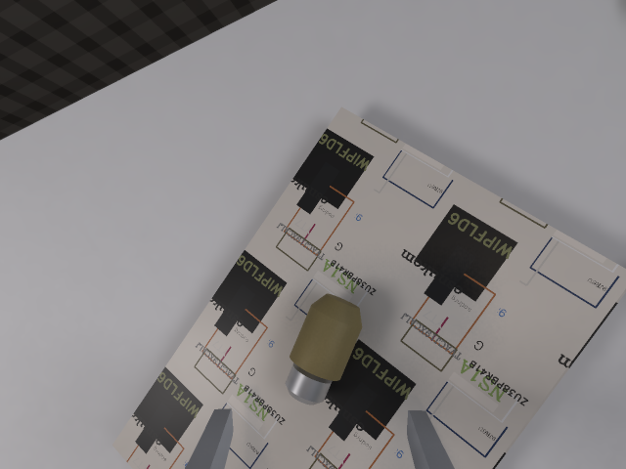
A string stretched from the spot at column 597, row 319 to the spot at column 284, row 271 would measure 0.131 m.
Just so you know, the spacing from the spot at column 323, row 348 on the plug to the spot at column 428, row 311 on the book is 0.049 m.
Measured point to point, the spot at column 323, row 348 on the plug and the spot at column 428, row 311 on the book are 0.049 m apart.
